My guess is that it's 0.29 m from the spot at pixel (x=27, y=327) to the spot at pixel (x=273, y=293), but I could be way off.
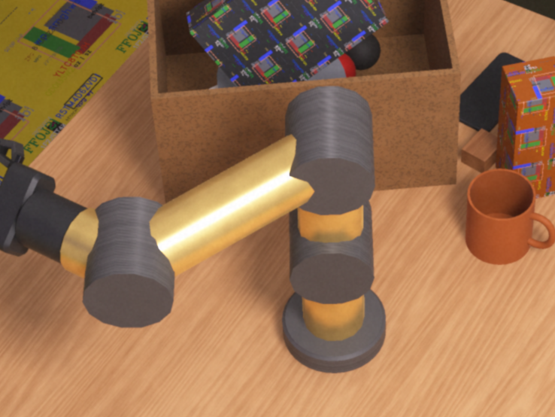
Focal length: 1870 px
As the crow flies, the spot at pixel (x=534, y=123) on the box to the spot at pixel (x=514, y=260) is 0.19 m.
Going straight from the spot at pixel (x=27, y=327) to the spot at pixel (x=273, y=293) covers 0.33 m.
